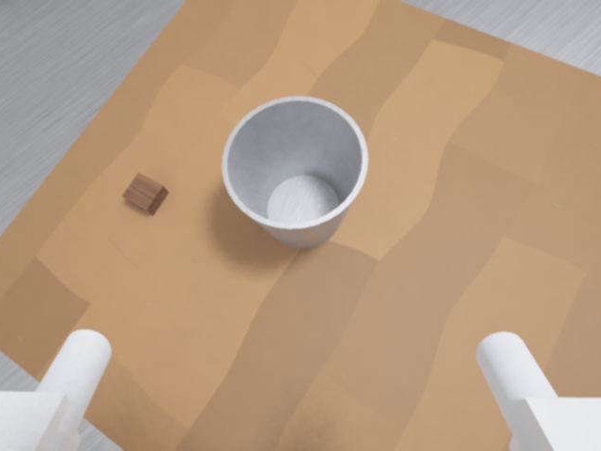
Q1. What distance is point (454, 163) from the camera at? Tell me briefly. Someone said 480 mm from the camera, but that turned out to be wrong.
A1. Estimated at 355 mm.

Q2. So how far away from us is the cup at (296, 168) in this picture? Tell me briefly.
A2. 348 mm from the camera.

